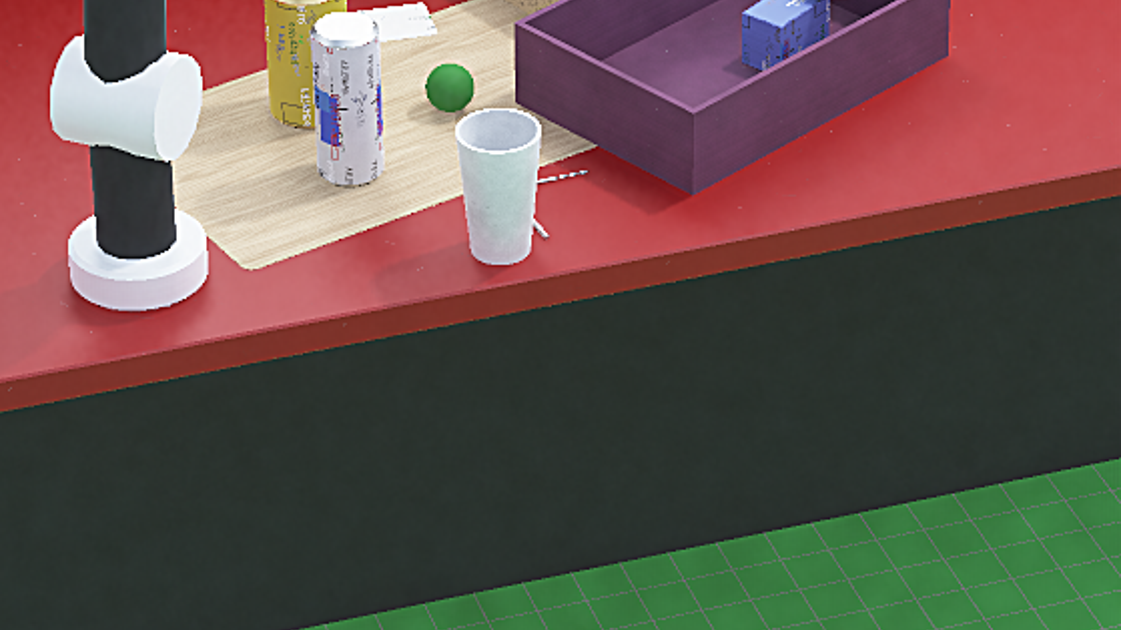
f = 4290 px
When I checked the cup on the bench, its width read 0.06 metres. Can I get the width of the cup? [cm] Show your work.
Physical span ≈ 6.0 cm (your figure)
No estimate is needed, so the answer is 6.0 cm.
